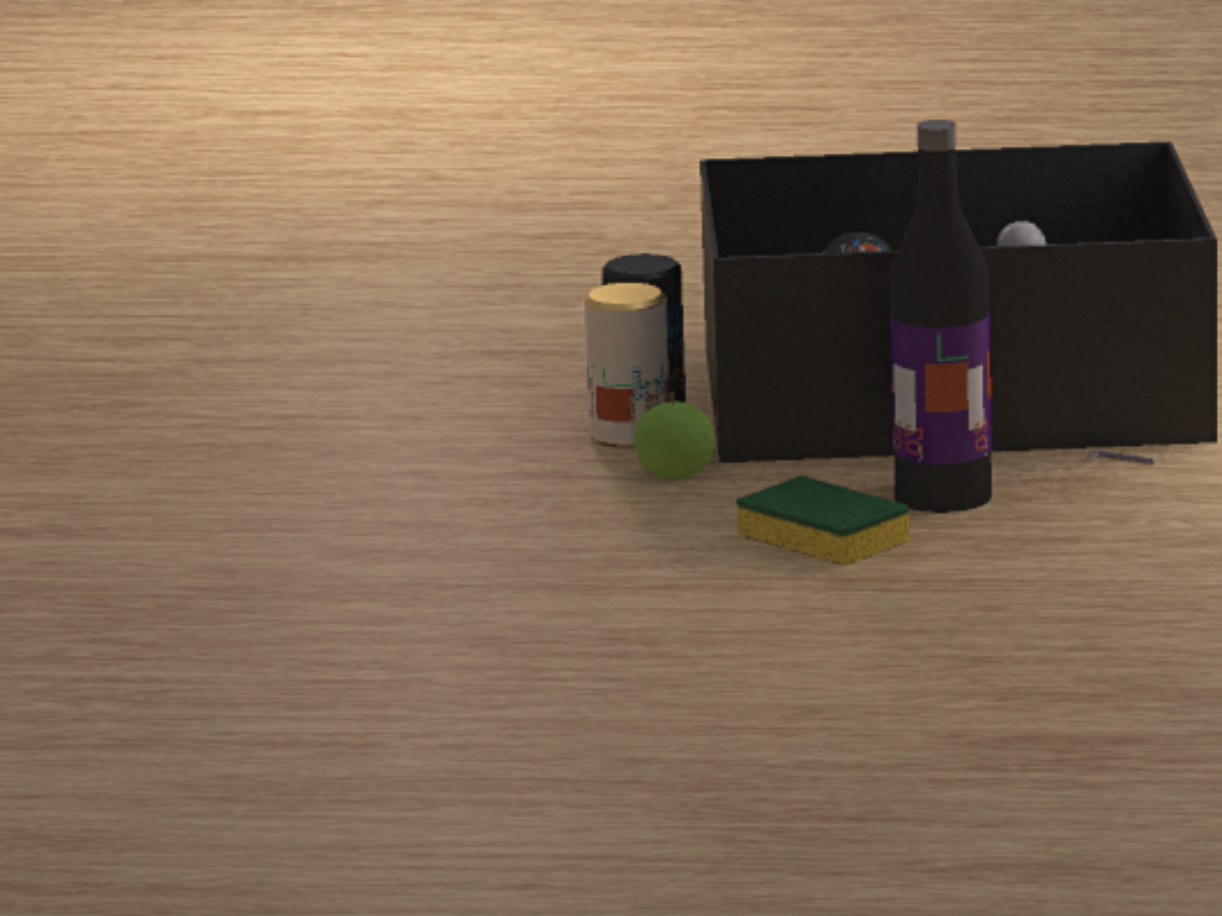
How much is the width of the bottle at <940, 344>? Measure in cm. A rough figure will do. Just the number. 7
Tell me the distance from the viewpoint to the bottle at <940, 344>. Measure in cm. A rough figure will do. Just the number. 405
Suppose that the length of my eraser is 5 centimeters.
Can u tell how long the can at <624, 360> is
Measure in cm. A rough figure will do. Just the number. 13
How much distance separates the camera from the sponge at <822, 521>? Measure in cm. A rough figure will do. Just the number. 399
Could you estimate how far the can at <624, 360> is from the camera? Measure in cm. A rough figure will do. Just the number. 423
